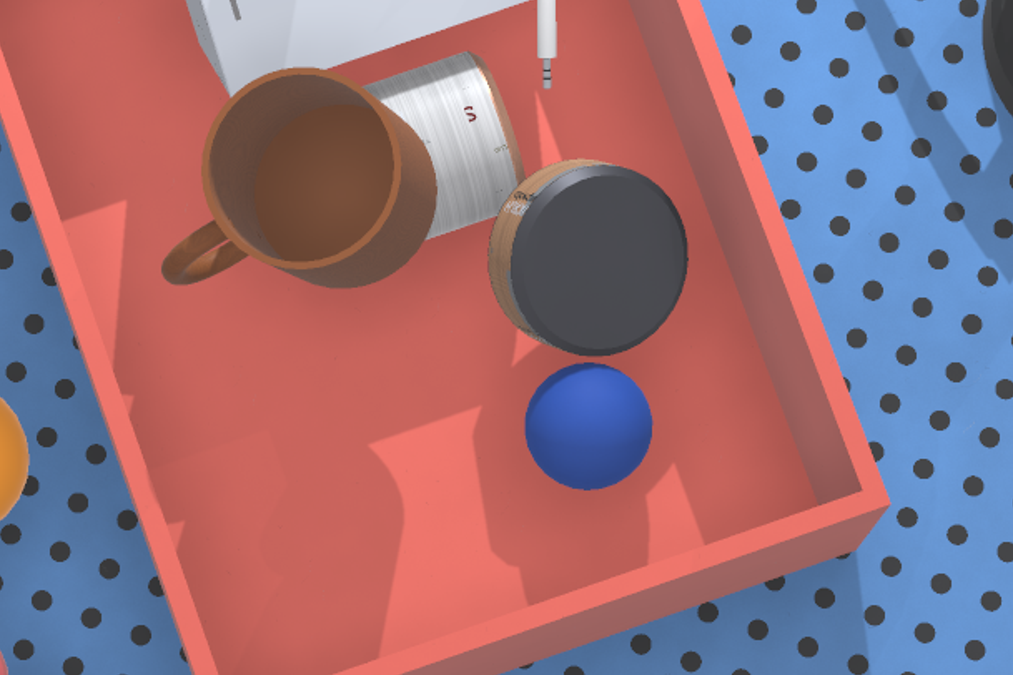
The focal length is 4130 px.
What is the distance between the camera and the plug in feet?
5.9ft.

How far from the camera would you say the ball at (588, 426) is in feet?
5.9ft.

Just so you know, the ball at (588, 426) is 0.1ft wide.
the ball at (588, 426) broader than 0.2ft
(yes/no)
No.

